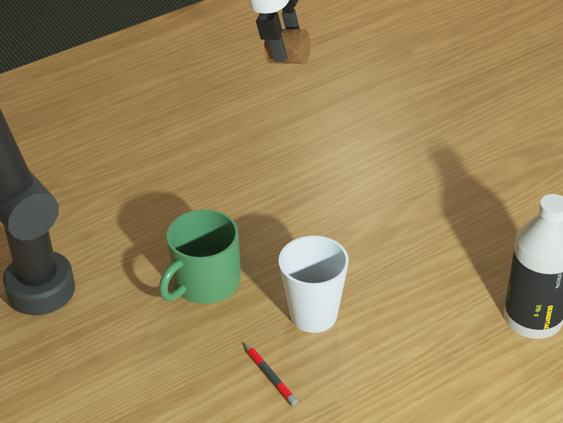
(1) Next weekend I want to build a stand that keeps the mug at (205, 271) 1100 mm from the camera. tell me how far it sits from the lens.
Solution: approximately 1310 mm
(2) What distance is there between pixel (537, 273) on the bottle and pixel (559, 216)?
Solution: approximately 72 mm
